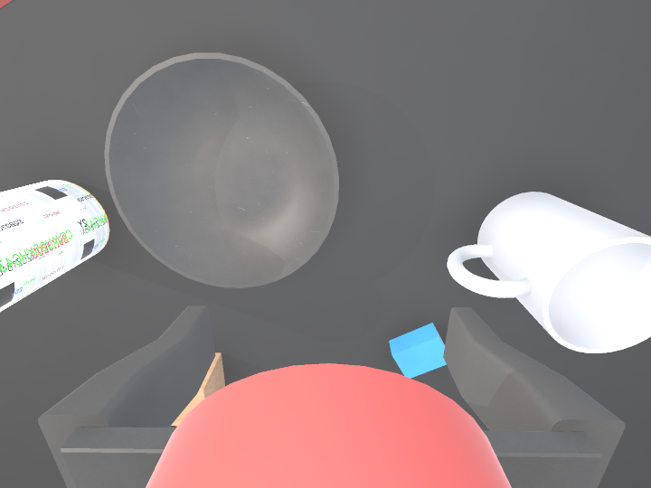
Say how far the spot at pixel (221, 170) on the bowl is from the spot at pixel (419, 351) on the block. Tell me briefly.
My estimate is 0.218 meters.
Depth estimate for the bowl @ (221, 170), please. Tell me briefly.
Maybe 0.248 meters.
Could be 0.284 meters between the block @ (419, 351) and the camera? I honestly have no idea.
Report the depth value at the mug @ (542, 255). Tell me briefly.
I'd estimate 0.187 meters.
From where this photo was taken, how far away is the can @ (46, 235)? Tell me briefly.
0.212 meters, roughly.
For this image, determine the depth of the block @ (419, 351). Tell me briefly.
The depth is 0.285 meters.
